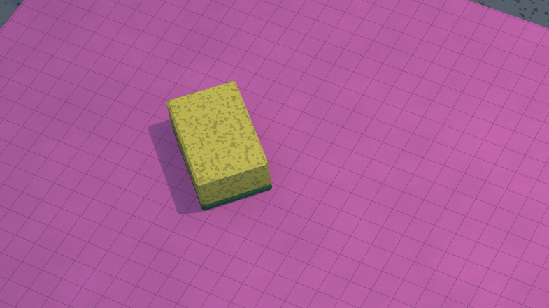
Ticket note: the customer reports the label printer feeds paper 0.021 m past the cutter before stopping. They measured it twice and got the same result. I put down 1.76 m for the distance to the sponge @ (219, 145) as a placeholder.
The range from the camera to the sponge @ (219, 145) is 1.3 m.
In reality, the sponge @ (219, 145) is 0.06 m wide.
